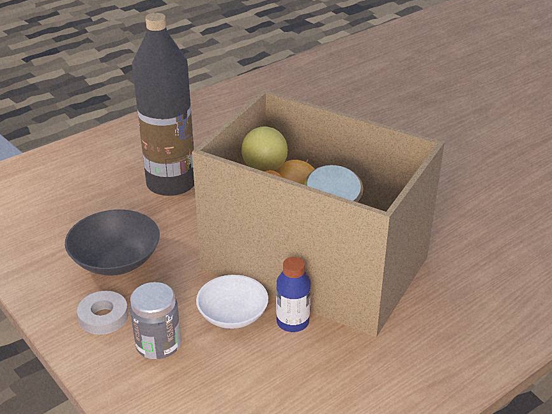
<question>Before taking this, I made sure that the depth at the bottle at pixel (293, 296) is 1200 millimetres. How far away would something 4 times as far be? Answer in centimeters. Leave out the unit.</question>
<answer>480</answer>
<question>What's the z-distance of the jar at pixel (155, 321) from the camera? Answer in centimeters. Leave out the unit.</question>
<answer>115.3</answer>
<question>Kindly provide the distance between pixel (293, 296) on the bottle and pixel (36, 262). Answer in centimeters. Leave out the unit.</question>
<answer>44.6</answer>
